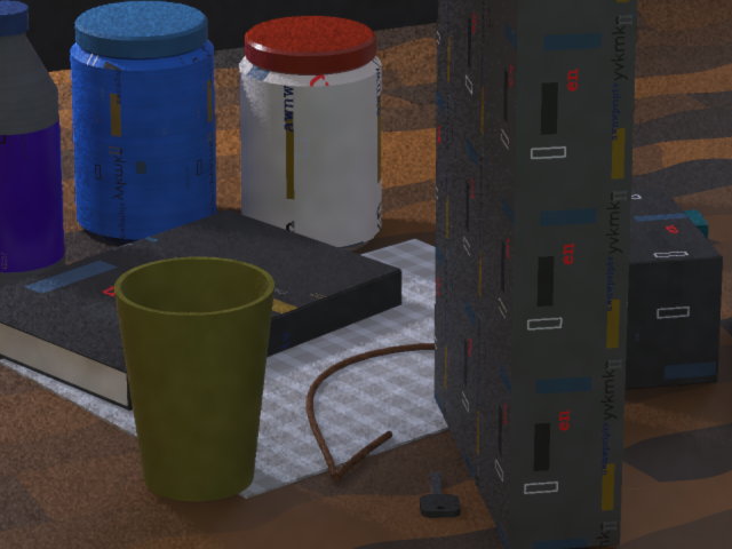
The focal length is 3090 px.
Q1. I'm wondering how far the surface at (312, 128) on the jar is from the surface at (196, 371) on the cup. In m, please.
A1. 0.36

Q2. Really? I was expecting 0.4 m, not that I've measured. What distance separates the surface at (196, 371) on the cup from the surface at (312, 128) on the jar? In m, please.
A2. 0.36

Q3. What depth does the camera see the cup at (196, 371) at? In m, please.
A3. 1.55

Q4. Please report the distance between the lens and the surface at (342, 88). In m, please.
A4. 1.87

